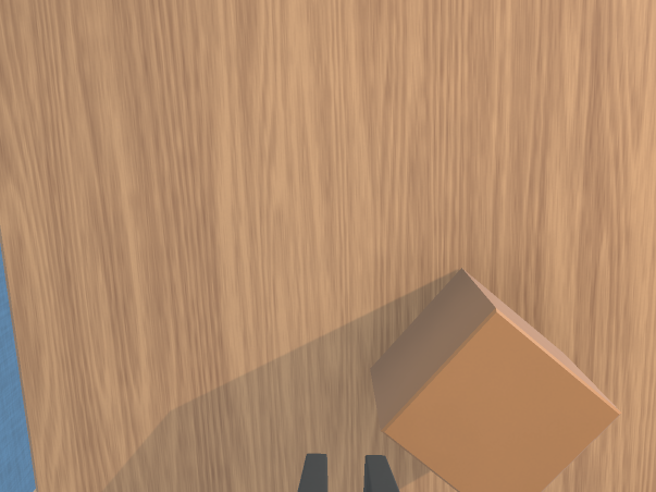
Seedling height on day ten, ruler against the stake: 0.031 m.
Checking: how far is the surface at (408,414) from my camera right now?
0.195 m
